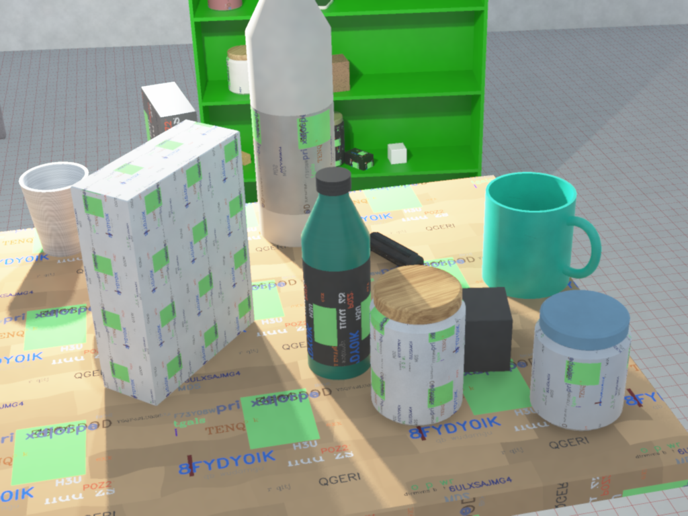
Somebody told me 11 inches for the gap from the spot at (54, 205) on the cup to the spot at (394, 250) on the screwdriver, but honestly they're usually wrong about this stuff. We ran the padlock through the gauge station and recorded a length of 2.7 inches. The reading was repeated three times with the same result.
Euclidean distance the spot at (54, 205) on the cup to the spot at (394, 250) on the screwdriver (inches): 14.3
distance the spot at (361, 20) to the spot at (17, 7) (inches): 84.5
